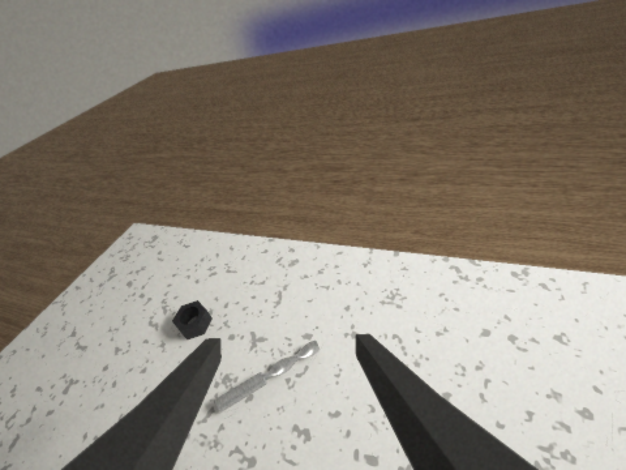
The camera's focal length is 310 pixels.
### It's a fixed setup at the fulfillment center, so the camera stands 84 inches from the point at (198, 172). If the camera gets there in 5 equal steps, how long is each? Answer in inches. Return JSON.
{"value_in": 16.8}

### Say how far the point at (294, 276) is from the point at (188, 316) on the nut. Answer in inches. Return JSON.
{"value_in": 4.8}

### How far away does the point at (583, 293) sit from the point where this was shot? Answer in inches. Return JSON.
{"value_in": 11.2}

